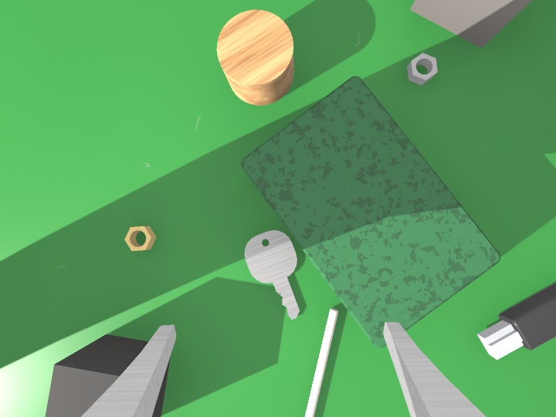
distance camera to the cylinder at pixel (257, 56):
0.16 m
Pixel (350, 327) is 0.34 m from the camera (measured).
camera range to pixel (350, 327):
0.34 m
